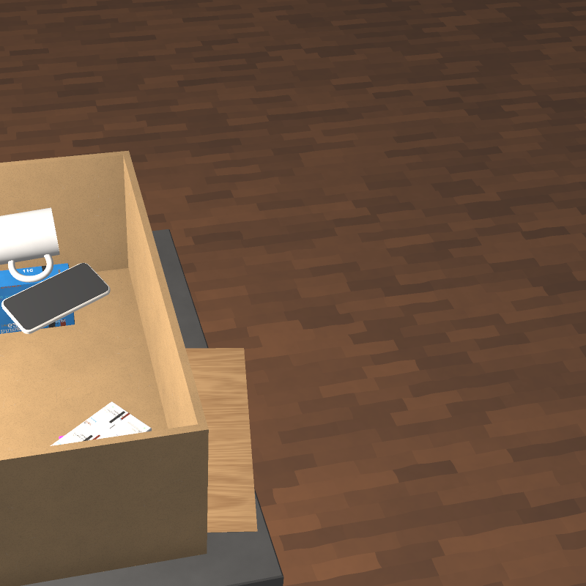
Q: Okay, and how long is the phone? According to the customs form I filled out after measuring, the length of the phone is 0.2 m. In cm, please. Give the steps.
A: True size = 20.0 cm (given)
Answer: 20.0 cm
